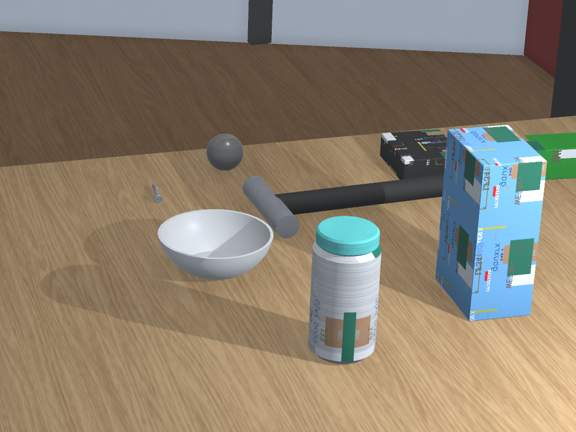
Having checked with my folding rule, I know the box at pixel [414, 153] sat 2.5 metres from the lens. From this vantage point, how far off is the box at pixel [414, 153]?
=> 2.5 metres.
